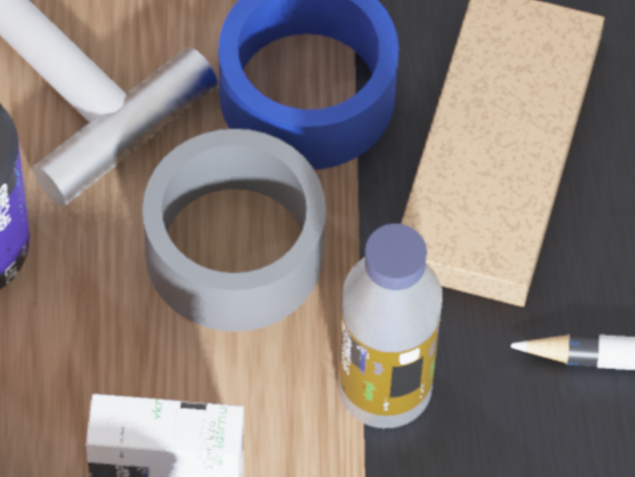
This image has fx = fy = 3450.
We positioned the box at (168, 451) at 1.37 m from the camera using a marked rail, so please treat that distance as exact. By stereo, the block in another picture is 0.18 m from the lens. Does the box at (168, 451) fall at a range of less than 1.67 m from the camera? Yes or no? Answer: Yes
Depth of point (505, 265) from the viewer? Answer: 1.47 m
